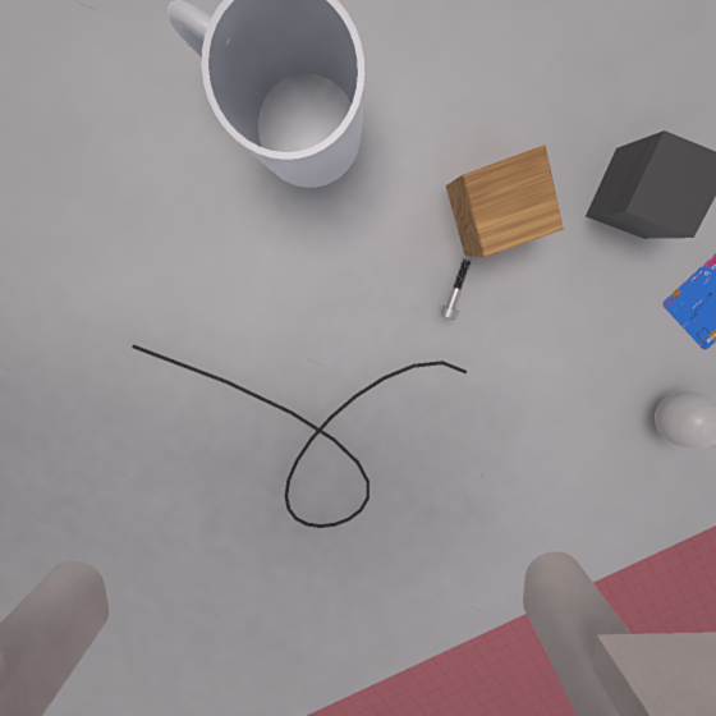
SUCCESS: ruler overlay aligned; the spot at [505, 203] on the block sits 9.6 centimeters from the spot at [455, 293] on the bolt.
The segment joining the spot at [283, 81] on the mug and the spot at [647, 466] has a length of 54.4 centimeters.
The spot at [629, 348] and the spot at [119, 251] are 52.4 centimeters apart.
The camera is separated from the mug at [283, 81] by 37.4 centimeters.
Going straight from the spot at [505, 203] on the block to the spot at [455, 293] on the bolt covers 9.6 centimeters.
